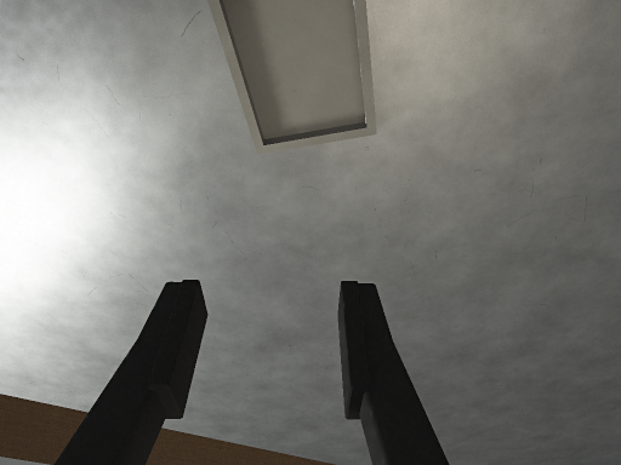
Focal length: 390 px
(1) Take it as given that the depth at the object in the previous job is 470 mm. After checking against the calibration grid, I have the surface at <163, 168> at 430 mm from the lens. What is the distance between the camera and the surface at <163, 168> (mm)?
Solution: Depth: 430 mm.
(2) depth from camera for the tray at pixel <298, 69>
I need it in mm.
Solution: That's 354 mm.
